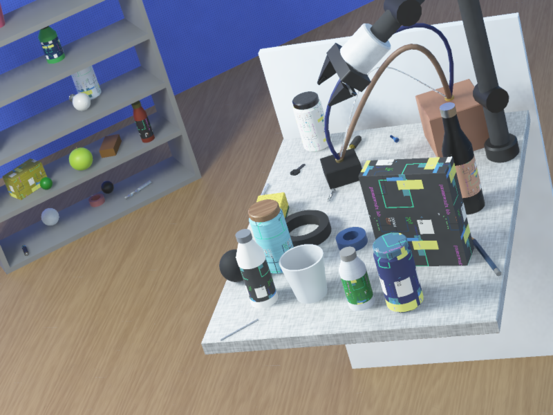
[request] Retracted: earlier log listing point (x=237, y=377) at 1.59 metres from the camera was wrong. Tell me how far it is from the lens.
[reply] 3.87 metres.
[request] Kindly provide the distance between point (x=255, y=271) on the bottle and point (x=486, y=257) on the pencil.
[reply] 0.43 metres.
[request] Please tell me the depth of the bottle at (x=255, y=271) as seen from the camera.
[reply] 2.79 metres.
